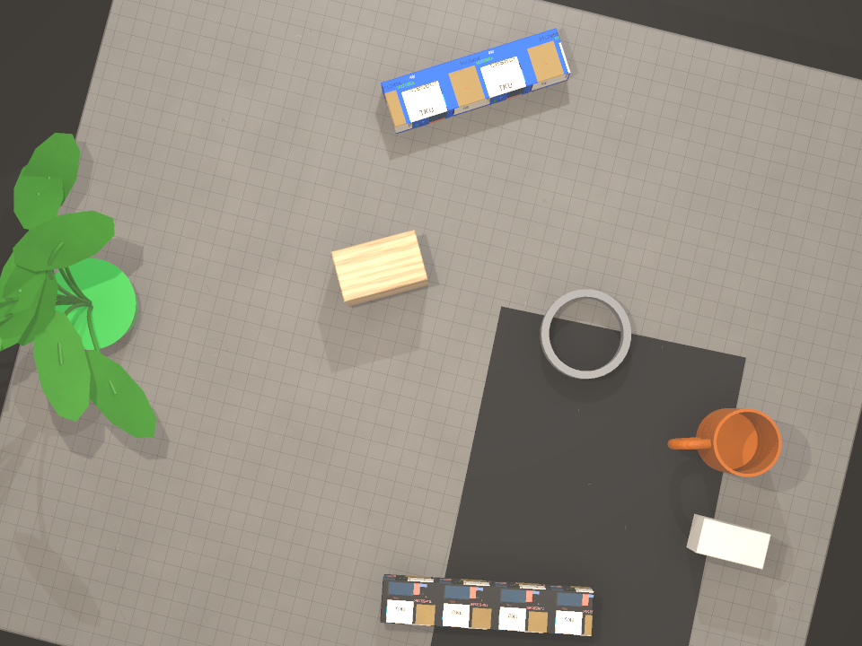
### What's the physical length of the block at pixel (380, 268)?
The true length of the block at pixel (380, 268), not its pixel size, is 8 cm.

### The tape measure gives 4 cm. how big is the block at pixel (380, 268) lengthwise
Along its longest axis, the block at pixel (380, 268) measures 4 cm.

